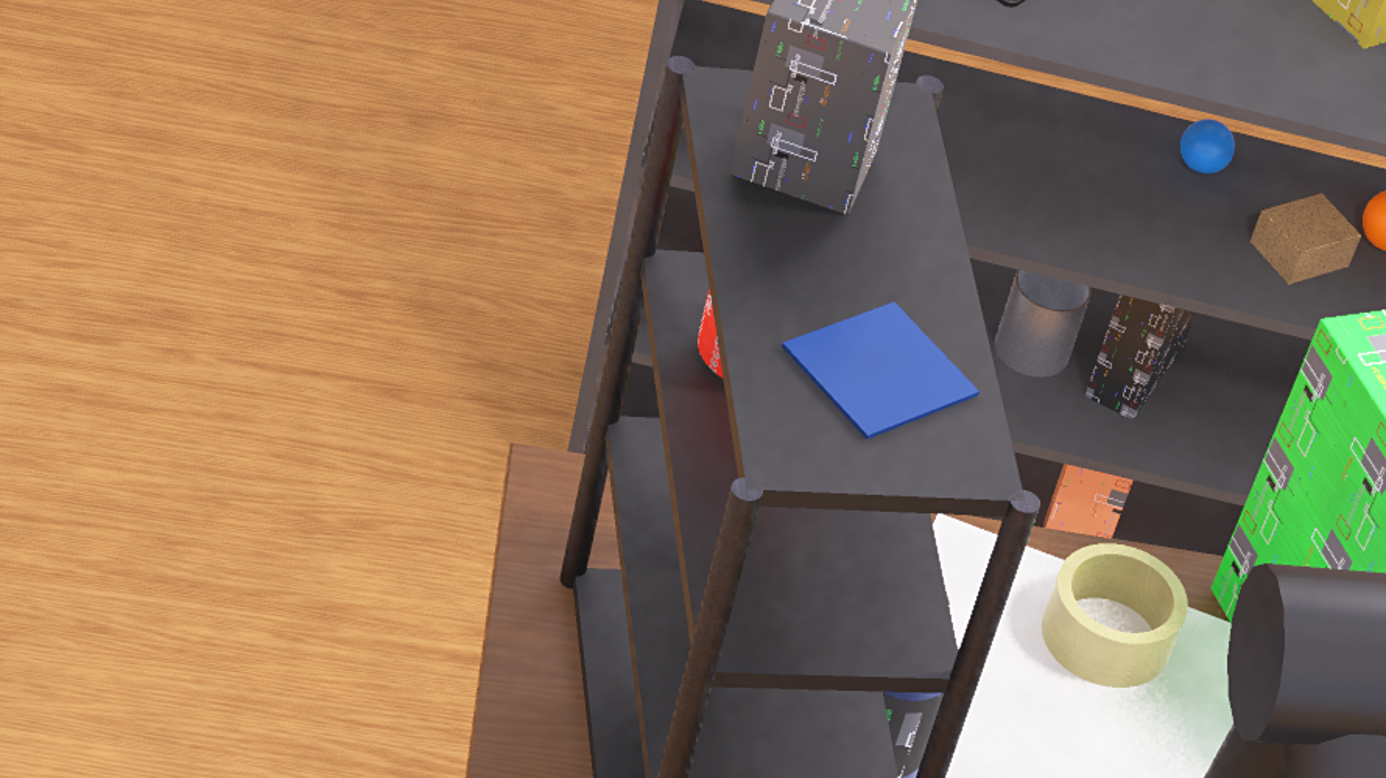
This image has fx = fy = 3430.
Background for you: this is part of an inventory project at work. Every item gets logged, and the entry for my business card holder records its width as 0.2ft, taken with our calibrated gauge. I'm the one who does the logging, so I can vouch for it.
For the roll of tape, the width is 0.3ft.
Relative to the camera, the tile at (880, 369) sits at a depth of 6.3ft.
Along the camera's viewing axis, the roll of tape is 8.2ft out.
